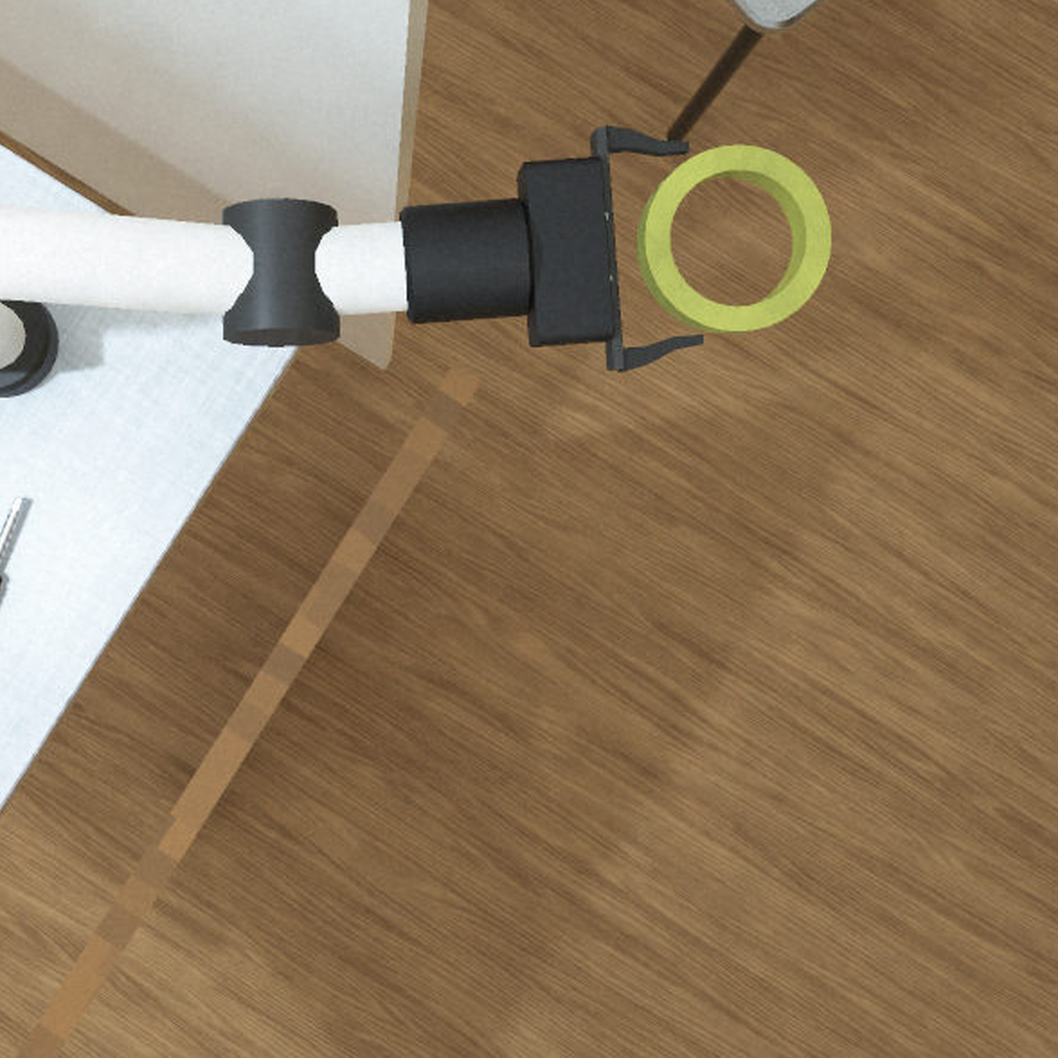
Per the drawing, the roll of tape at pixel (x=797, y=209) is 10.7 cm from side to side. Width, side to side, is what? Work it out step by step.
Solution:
Actual size ≈ 10.7 cm (as stated)
So the width is 10.7 cm.
